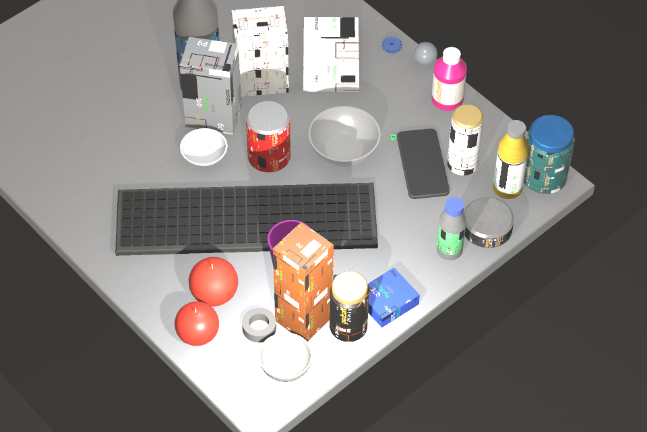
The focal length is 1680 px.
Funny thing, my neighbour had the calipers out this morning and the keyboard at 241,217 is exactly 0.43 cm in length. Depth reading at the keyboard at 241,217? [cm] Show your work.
0.43 cm can't be right, so I'll go by the picture.
True span ≈ 43.3 cm
Opposite edges: (116, 222), (375, 215)
Apparent span = √((375 - 116)² + (222 - 215)²) = 259 px
Depth = focal length · true span / apparent span = 1680 · 43.3 / 259 = 280.9 cm
